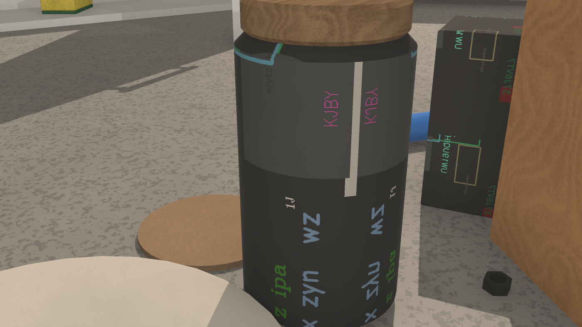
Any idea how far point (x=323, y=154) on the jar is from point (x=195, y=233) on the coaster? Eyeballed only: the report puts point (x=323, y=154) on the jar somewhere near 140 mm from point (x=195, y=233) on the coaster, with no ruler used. 148 mm
